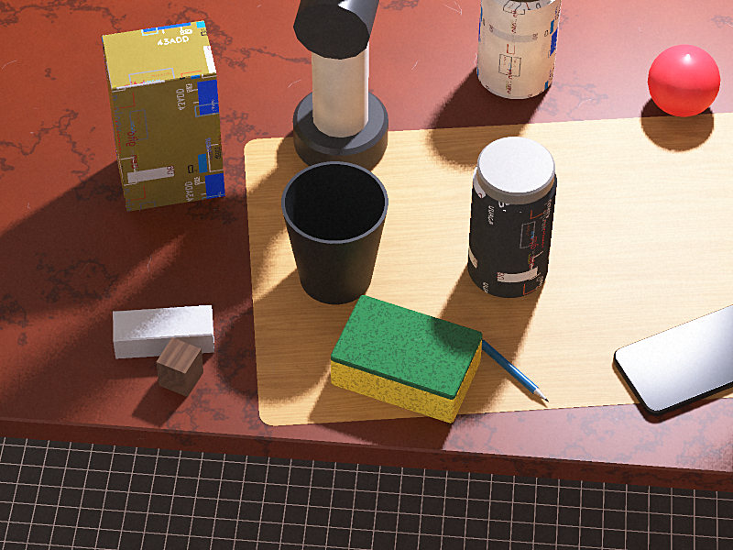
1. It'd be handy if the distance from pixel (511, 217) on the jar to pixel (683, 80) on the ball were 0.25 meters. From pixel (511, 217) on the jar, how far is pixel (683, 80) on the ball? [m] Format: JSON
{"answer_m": 0.28}
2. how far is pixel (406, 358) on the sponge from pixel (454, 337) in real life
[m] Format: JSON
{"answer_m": 0.05}
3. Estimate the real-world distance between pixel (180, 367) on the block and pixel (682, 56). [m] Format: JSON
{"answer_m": 0.55}
